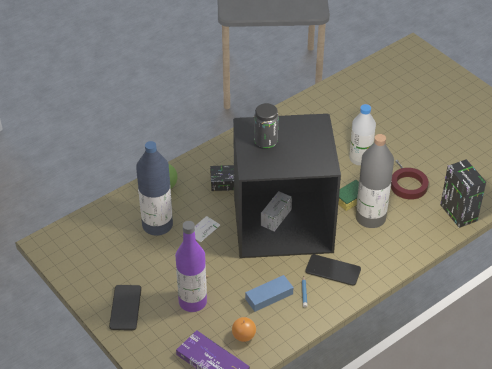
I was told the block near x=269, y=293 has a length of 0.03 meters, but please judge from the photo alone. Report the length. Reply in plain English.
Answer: I'd say 0.13 meters.
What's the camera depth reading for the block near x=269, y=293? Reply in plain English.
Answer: Close to 2.87 meters.
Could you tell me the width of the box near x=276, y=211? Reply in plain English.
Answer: Roughly 0.06 meters.
